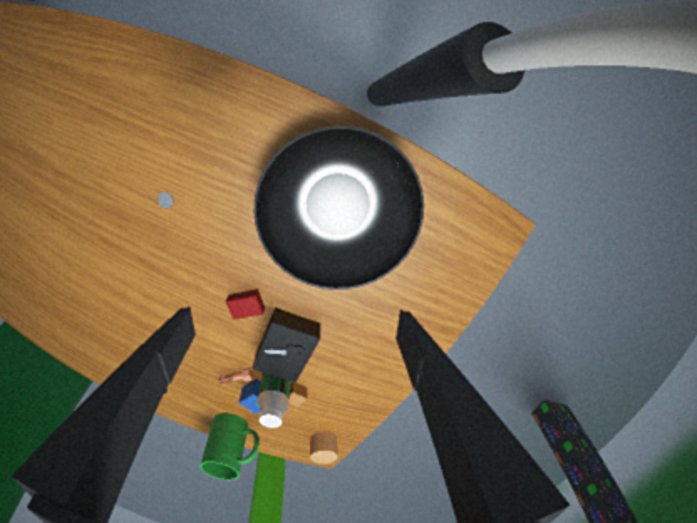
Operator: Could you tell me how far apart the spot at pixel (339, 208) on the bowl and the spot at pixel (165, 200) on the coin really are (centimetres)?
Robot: 22 cm
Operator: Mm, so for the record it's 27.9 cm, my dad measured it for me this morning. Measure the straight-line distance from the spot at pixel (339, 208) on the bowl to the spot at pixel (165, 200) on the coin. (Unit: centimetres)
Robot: 27.9 cm
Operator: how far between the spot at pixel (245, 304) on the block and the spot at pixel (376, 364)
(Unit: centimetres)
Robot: 28.9 cm
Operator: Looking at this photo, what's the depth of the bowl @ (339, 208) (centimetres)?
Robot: 47.5 cm
